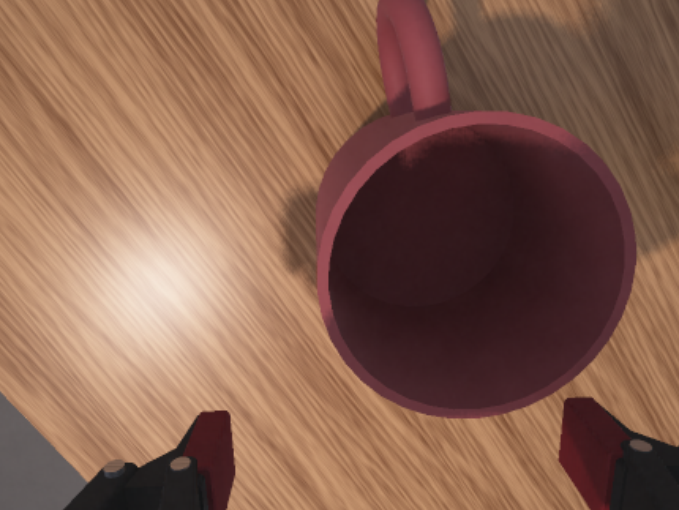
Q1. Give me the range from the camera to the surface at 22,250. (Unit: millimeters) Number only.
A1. 215

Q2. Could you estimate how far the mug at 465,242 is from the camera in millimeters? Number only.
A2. 218

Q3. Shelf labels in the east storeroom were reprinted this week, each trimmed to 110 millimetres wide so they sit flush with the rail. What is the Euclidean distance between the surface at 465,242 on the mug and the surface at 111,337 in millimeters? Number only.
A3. 155

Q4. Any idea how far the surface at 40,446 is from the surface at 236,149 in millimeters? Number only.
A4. 1169

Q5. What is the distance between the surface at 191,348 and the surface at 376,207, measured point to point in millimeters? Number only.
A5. 100

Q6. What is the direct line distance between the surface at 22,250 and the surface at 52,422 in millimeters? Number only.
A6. 79

